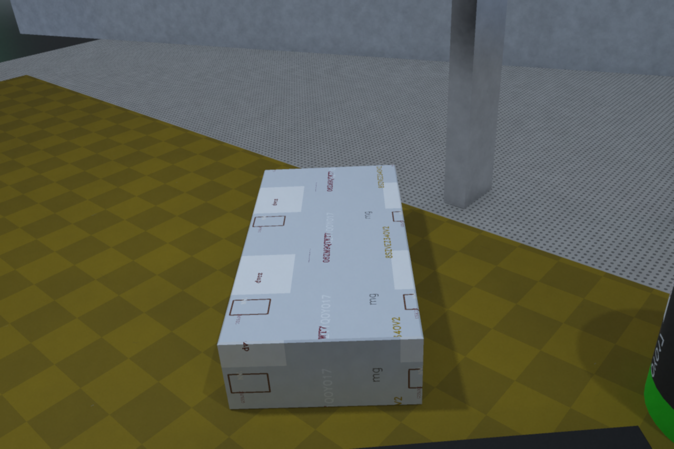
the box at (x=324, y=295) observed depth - 27.8 cm
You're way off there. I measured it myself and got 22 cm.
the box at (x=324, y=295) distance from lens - 22 cm
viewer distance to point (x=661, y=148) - 195.4 cm
